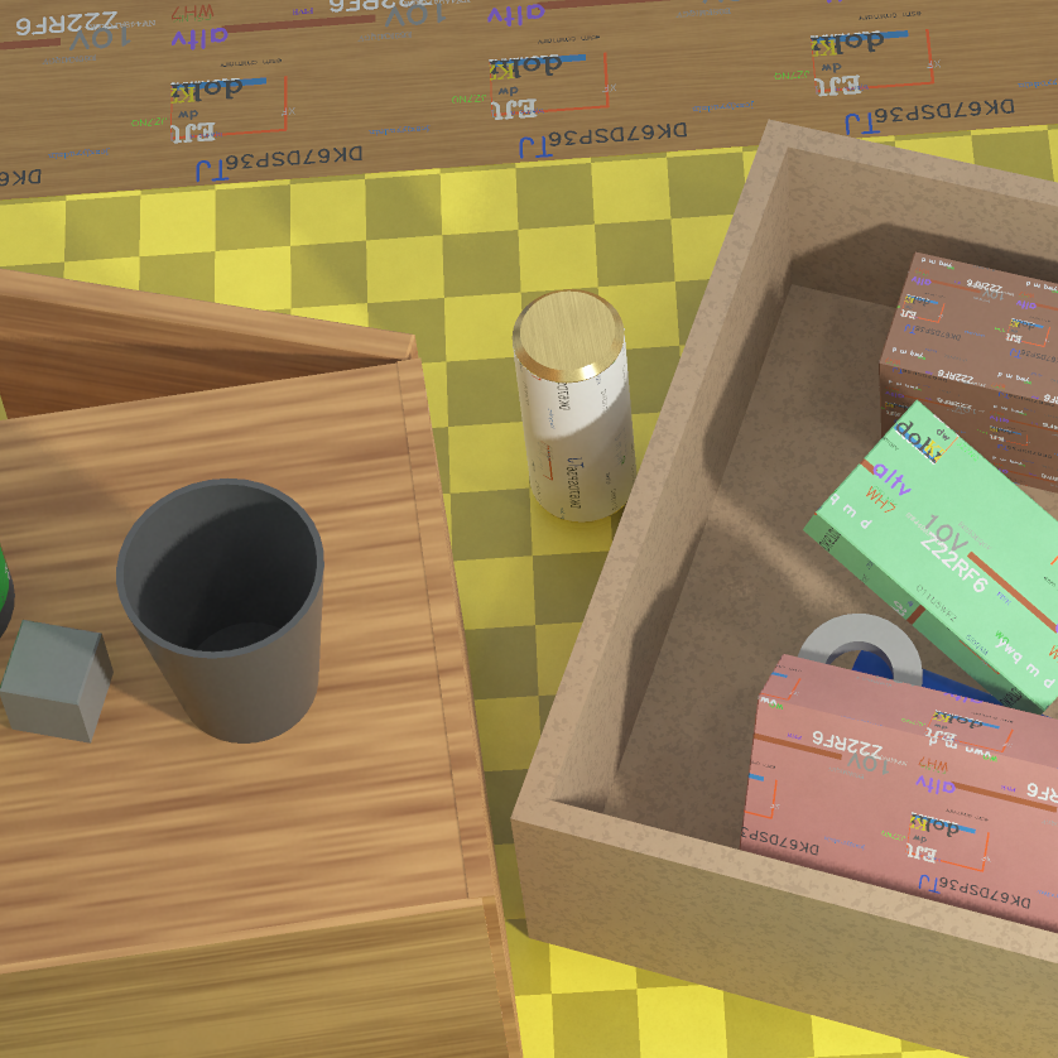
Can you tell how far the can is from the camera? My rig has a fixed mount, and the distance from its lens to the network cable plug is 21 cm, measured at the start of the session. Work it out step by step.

Physical size ≈ 5.1 cm
Opposite edges: (522, 410), (629, 401)
Apparent size = √((629 - 522)² + (410 - 401)²) = 107 px
Focal length ≈ 4260 px
Depth = focal length · physical size / apparent size = 4260 · 5.1 / 107 = 203.0 cm
